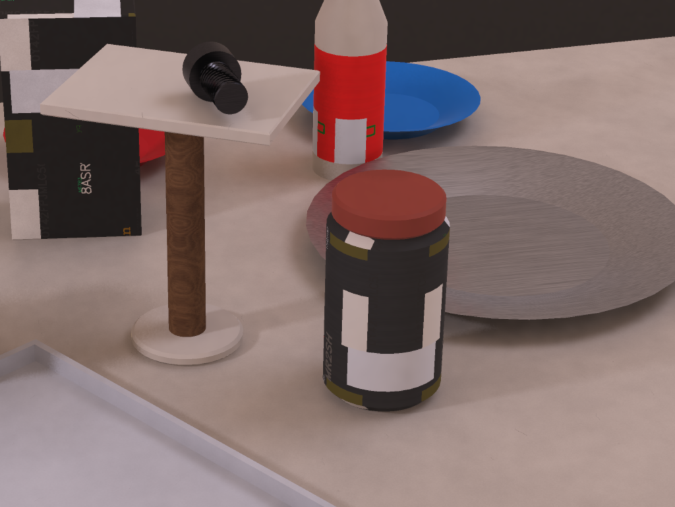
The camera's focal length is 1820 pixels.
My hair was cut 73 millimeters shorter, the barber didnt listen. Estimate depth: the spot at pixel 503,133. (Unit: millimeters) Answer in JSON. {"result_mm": 1447}
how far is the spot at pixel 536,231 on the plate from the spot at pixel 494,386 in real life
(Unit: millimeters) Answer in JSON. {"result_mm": 209}
